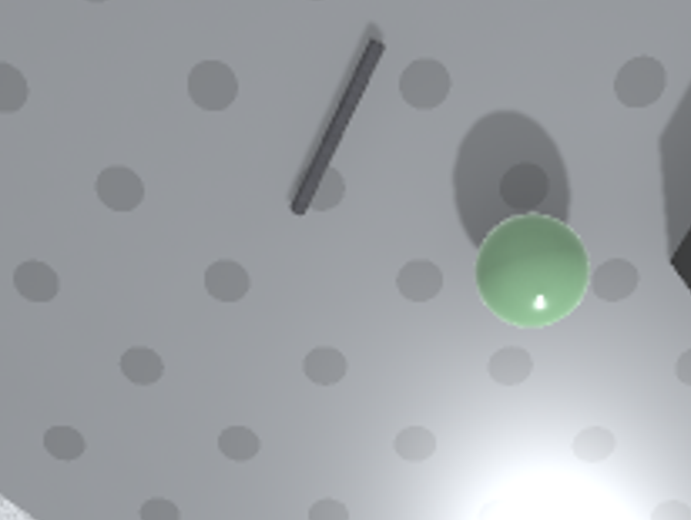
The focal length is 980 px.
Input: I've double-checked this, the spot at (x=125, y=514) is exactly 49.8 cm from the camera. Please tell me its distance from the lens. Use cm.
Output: 49.8 centimetres
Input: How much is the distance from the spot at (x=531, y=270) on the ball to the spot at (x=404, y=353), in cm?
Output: 9 centimetres
